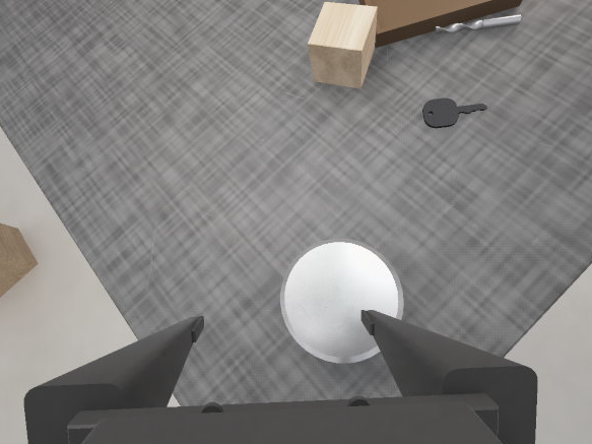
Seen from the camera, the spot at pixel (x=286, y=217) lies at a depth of 0.29 m.
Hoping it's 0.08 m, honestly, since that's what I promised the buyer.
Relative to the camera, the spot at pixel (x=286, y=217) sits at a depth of 0.29 m.
